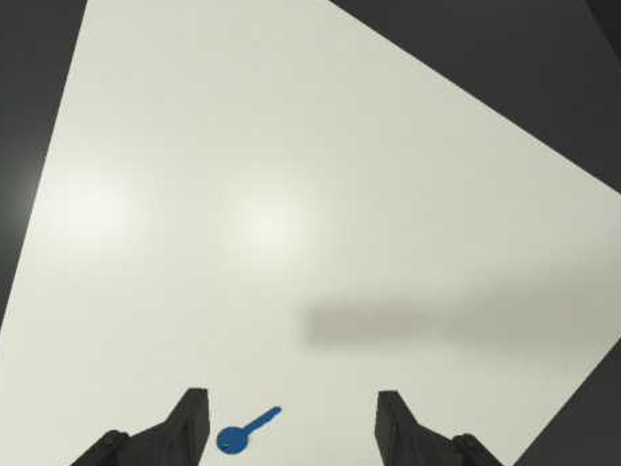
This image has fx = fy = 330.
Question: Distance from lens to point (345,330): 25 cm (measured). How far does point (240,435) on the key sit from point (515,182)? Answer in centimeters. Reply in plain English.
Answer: A straight line from point (240,435) on the key to point (515,182) would be 28.5 cm long.

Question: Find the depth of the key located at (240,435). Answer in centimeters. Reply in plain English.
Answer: Measured from the camera, the key located at (240,435) is 25.3 cm away.

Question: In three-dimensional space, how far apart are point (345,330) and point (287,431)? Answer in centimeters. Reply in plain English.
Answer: A string stretched from point (345,330) to point (287,431) would measure 10.6 cm.

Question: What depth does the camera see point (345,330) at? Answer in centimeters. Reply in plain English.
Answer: In camera coordinates, point (345,330) has a depth of 25 cm.

